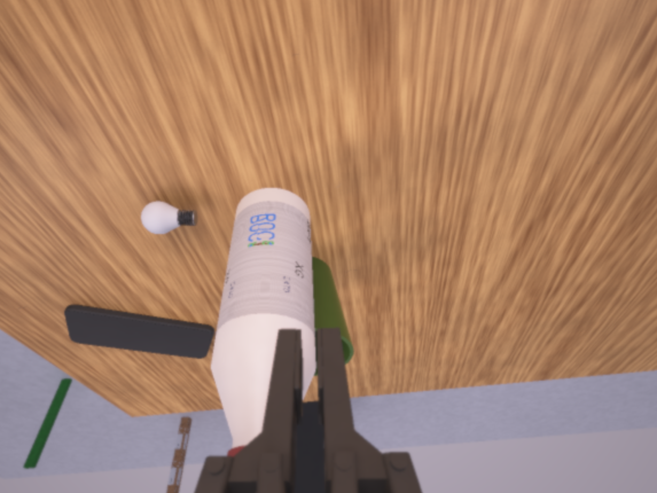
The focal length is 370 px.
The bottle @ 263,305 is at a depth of 197 mm.
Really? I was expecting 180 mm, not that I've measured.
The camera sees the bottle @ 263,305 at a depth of 197 mm.
